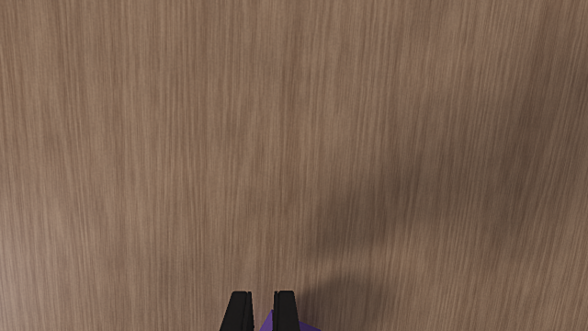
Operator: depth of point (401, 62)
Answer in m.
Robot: 0.128 metres
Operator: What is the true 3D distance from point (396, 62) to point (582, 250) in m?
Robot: 0.123 metres
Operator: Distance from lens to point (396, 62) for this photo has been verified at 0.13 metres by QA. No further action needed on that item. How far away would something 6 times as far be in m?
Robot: 0.78 metres
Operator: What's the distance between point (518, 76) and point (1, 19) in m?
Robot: 0.191 metres
